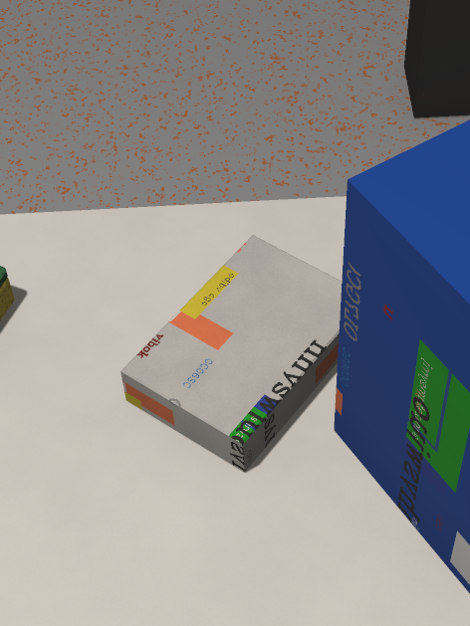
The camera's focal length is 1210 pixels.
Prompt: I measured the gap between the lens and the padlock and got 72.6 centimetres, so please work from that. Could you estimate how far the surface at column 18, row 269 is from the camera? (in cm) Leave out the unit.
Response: 60.1

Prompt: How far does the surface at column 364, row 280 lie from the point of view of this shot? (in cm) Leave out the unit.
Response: 43.6

